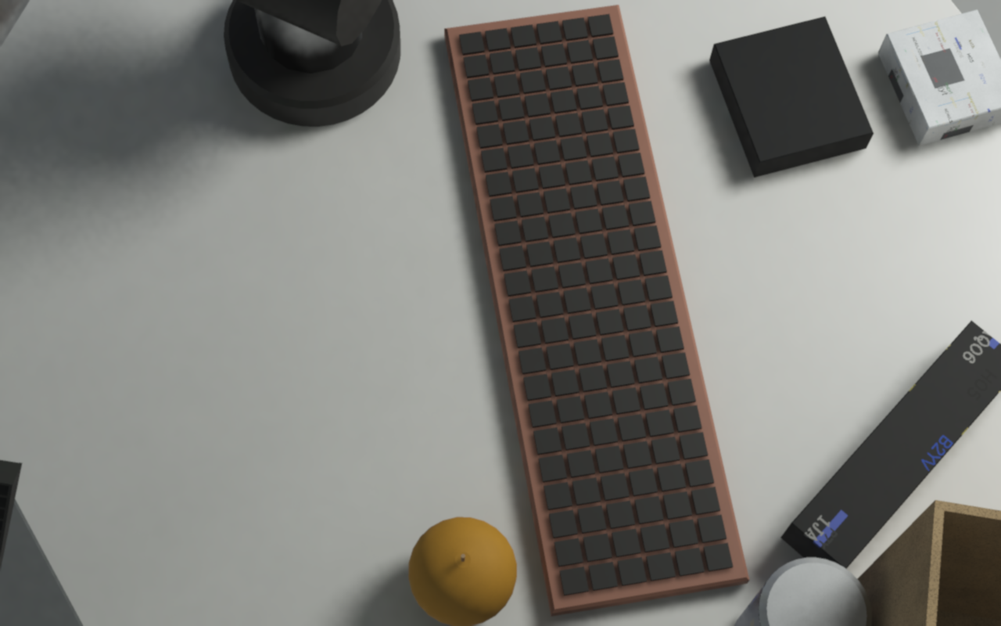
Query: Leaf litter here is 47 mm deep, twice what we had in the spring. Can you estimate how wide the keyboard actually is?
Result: 130 mm
